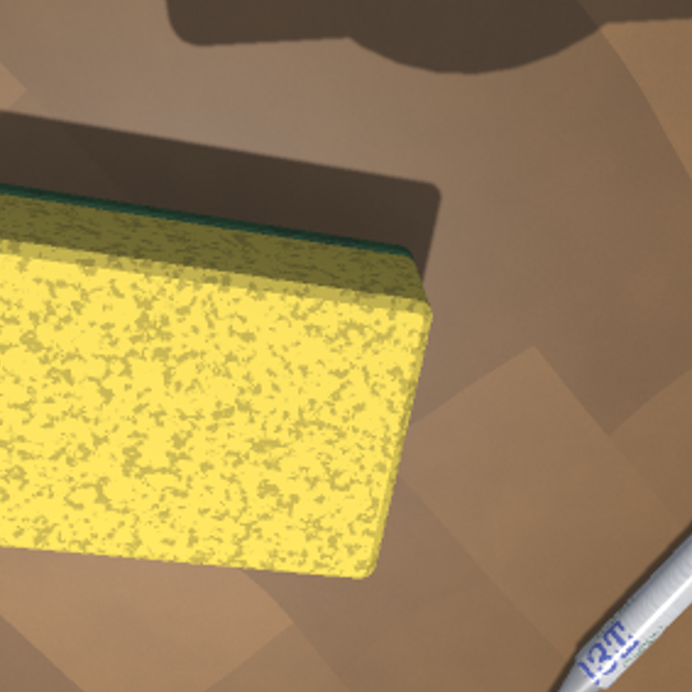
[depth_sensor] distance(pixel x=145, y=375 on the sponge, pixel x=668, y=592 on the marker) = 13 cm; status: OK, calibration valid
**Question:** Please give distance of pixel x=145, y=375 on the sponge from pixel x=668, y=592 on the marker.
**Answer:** 13 cm

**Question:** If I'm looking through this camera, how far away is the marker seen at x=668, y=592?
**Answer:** around 23 cm

